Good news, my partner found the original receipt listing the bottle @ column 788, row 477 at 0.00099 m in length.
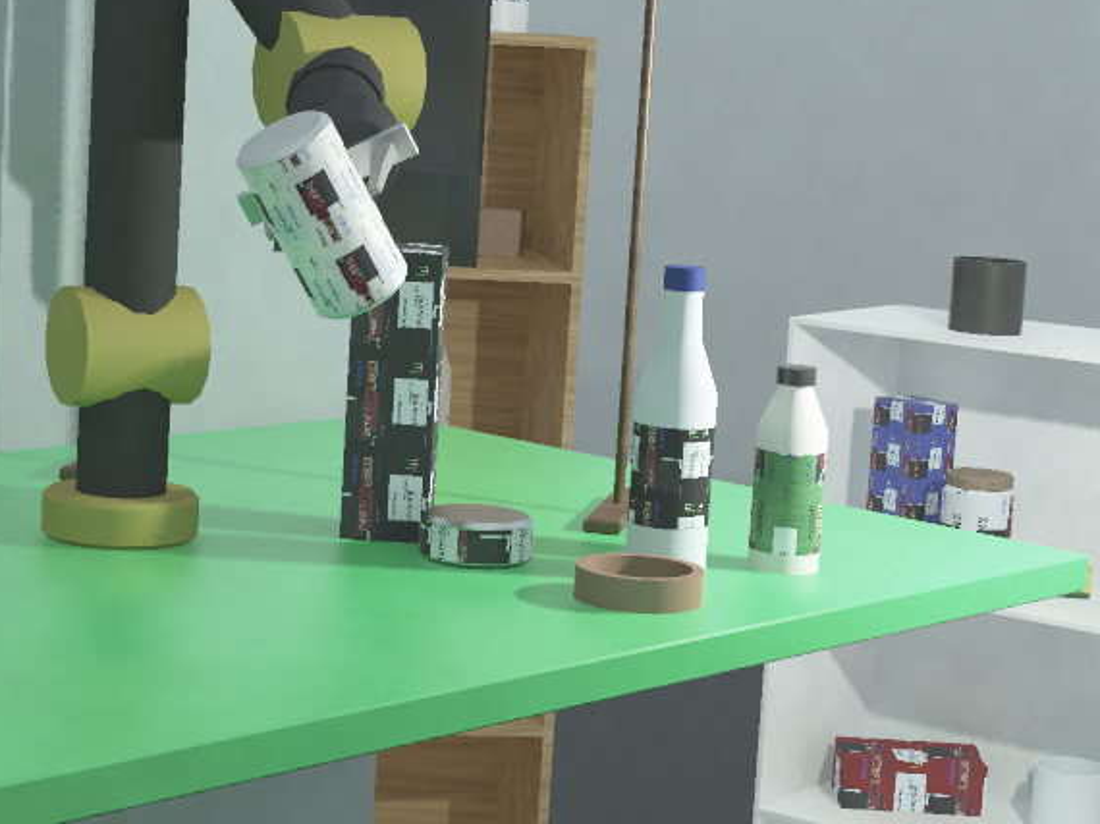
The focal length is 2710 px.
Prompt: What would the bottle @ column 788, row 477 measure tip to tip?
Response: It looks closer to 0.16 m, so I'd double-check that 0.00099 m.

